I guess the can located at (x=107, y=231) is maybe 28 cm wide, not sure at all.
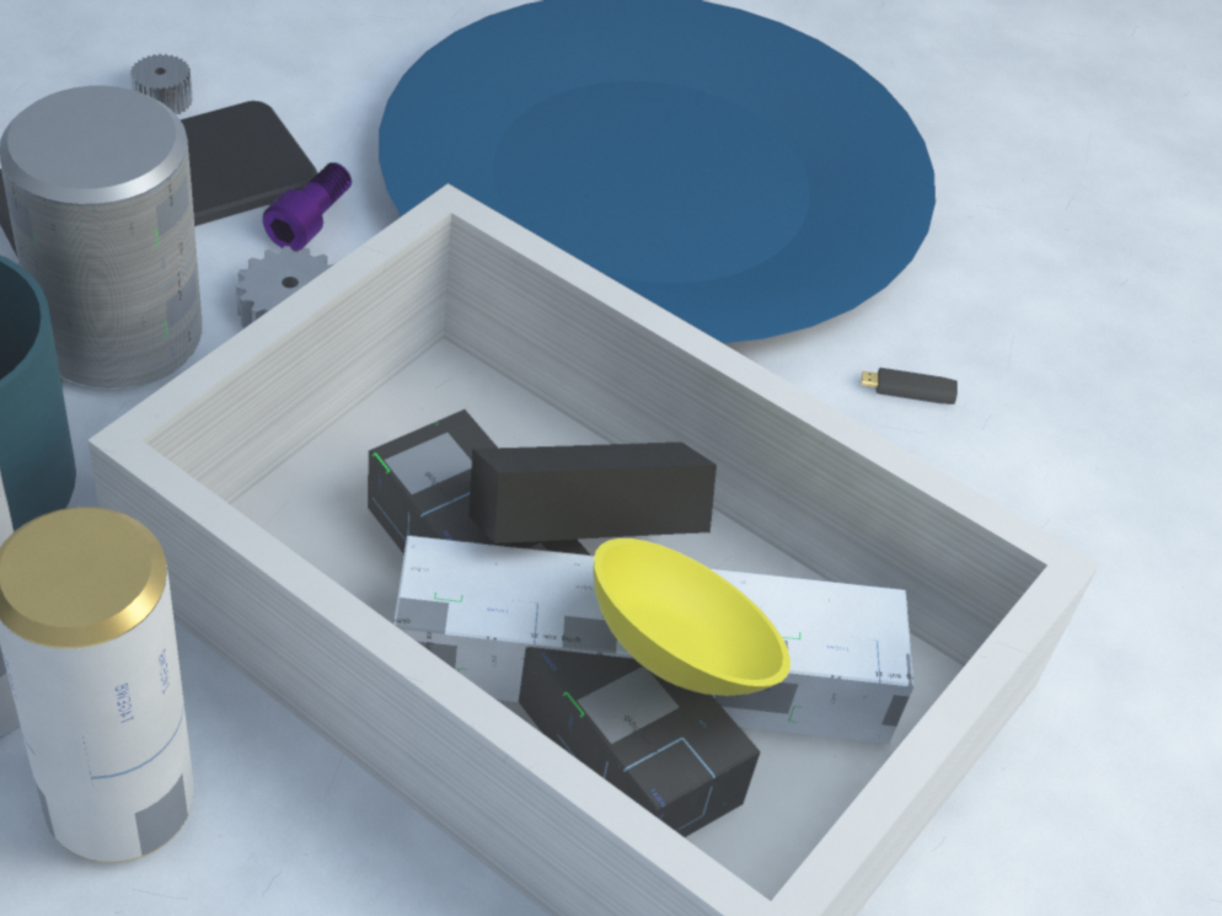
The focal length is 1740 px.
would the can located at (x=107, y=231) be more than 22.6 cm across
No
